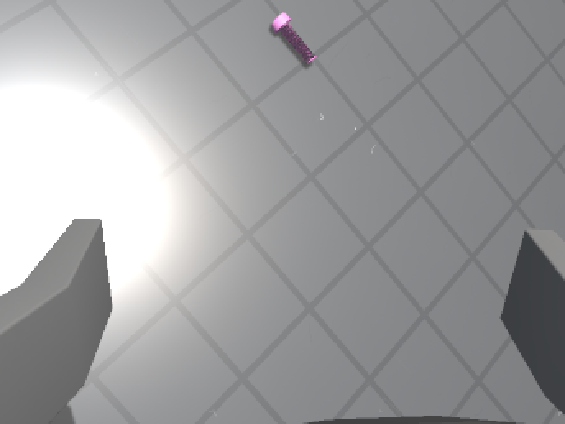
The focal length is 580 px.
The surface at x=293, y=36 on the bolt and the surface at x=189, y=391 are 0.164 meters apart.
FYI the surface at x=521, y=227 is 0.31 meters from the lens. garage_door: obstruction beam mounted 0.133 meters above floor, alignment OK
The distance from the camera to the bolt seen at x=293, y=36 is 0.269 meters.
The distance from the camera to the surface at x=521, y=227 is 0.31 meters.
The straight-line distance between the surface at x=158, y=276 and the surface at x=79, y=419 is 0.06 meters.
